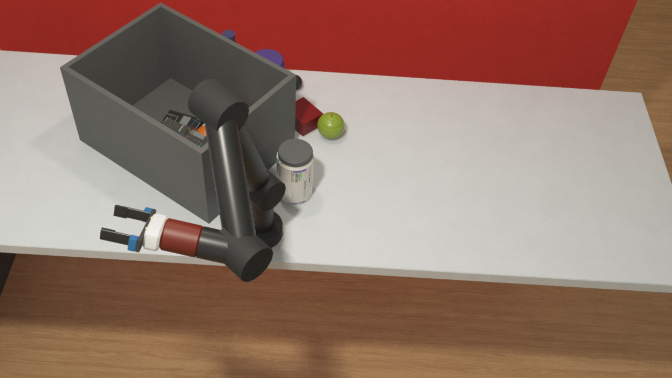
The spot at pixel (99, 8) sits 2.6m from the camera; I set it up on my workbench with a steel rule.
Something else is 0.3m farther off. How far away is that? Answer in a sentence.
That comes to 2.9m.
